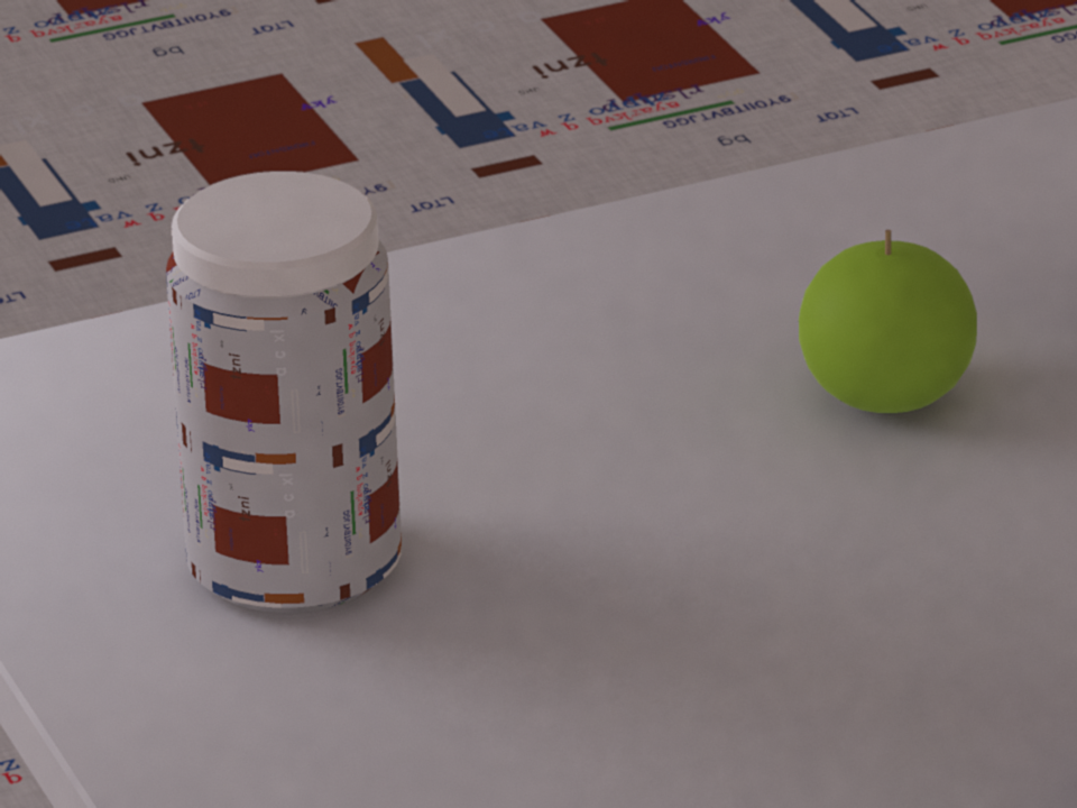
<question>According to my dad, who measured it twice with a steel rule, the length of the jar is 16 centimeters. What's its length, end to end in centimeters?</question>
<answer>16</answer>
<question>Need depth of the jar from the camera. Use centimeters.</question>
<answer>196</answer>
